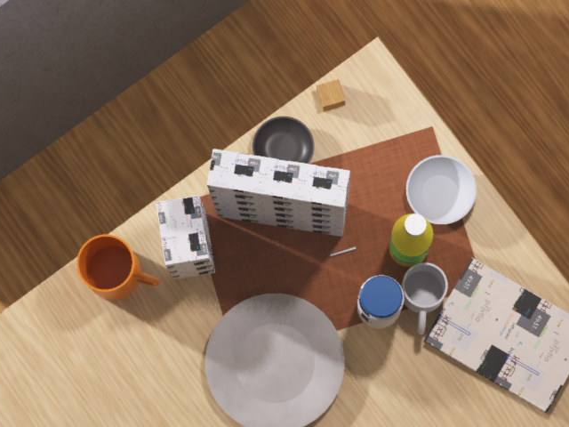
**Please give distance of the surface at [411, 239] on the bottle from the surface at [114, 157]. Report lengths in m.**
1.07

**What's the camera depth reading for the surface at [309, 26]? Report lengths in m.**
3.72

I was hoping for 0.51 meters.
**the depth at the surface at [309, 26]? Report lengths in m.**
3.72

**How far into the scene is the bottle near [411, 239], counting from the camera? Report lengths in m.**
2.75

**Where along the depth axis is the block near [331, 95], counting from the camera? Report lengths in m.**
2.94

